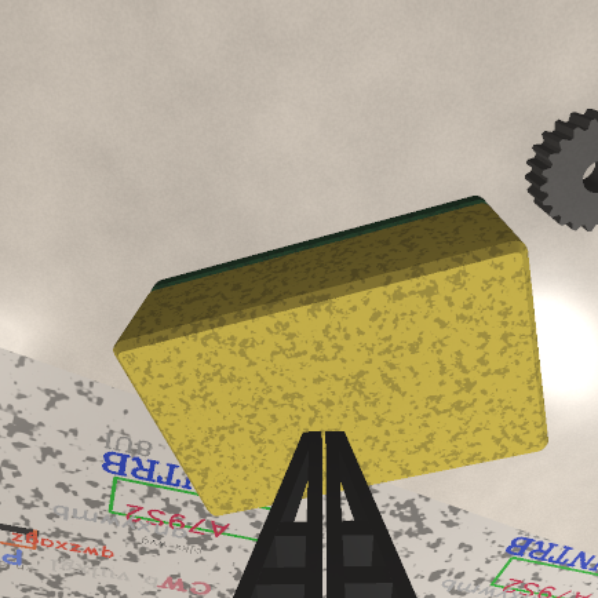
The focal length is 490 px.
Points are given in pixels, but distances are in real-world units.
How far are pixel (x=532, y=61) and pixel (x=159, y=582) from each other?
approx. 10 inches
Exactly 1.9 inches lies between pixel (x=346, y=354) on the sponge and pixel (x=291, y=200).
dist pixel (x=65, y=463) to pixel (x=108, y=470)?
approx. 0.6 inches
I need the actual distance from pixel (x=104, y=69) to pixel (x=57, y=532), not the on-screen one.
approx. 7.5 inches
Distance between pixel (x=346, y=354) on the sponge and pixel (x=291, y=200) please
1.9 inches
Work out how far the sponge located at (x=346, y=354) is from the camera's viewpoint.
approx. 4.8 inches
